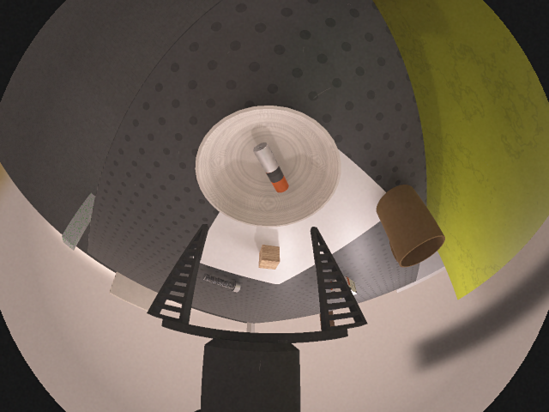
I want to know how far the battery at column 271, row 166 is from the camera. 0.203 metres
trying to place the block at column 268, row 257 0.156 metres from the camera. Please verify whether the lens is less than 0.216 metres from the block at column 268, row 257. Nope
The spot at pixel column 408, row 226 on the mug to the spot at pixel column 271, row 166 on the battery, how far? 0.203 metres
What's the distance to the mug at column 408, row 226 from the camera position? 0.205 metres
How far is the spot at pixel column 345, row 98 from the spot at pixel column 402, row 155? 0.125 metres
